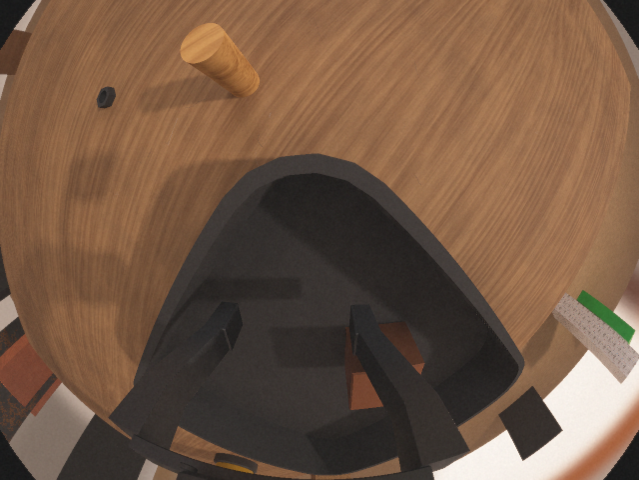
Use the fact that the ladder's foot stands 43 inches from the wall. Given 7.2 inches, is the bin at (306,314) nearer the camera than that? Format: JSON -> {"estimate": true}
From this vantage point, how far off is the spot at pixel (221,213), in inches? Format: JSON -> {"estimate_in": 3.1}
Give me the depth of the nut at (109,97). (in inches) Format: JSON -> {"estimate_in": 3.9}
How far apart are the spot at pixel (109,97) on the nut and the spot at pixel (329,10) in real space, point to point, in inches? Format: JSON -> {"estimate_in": 6.8}
